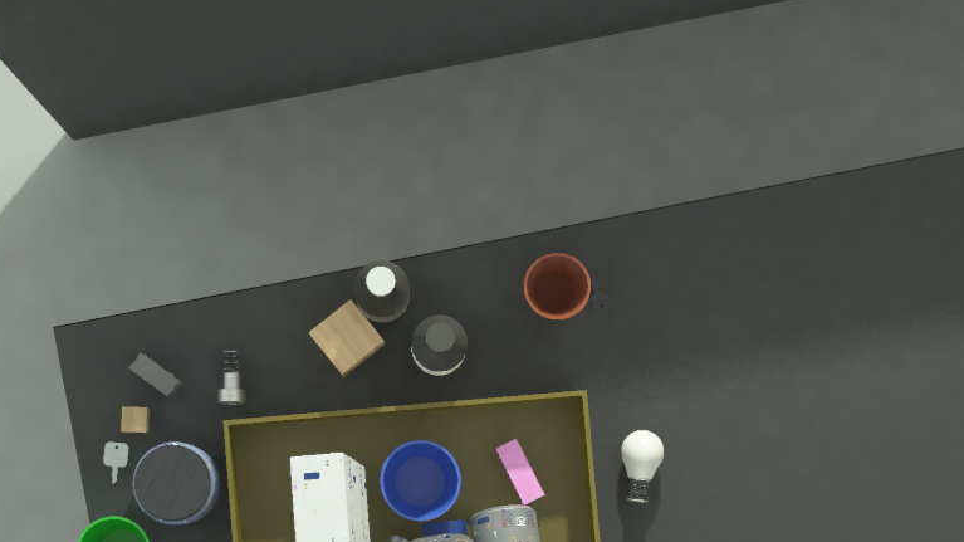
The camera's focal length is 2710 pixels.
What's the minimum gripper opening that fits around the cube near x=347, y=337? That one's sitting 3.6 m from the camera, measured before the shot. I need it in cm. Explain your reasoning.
Depth ~ 360.0 cm (as stated)
Edges: (325, 355), (368, 321)
Size in the image = sqrt((368 - 325)**2 + (355 - 321)**2) = 55 px
True size = depth * size in the image / focal length = 360.0 * 55 / 2710 = 7.3 cm
